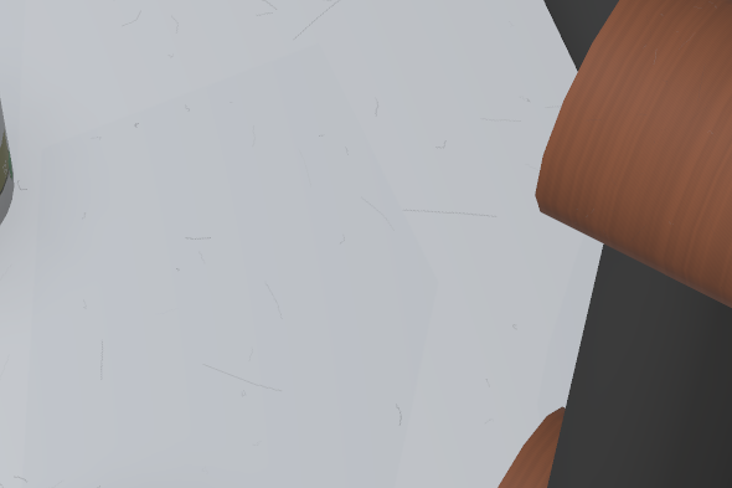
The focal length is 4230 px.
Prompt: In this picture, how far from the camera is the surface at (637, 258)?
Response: 47.2 in or so.

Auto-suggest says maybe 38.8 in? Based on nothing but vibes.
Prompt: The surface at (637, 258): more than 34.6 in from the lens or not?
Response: Yes.

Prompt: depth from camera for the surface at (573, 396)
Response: That's 50.6 in.

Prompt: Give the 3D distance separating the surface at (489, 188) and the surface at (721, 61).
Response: I get 15.6 in.

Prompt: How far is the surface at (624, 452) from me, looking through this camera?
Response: 49.9 in from the camera.

